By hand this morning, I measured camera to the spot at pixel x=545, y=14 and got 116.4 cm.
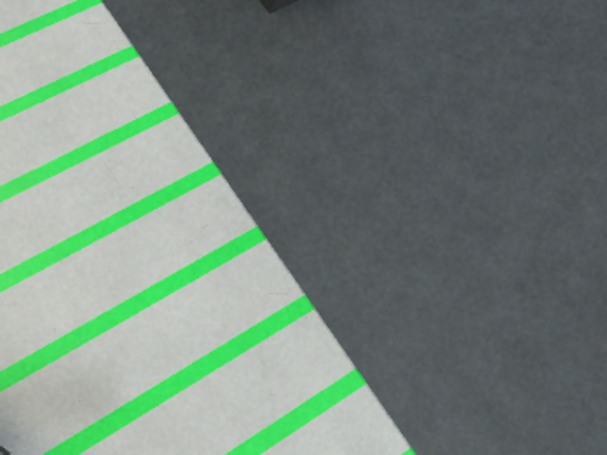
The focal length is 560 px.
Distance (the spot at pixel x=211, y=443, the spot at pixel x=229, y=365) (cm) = 2.7
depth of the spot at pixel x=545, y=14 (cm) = 116.4
